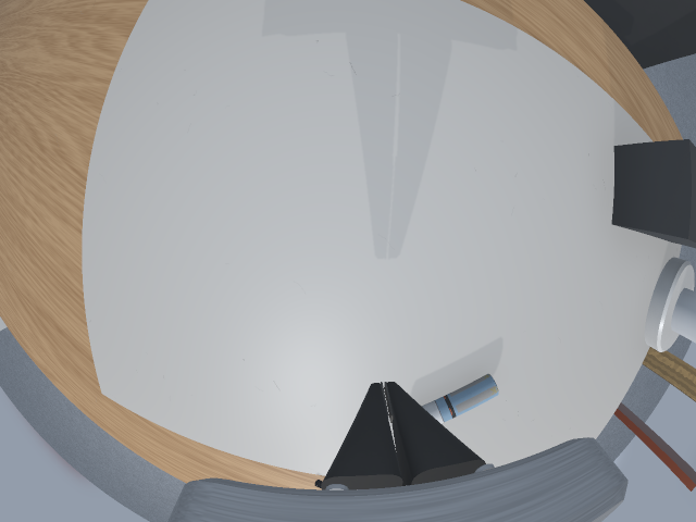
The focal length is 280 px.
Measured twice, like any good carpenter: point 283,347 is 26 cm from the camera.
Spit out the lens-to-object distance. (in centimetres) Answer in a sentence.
Point 283,347 has a depth from the camera of 26 cm.
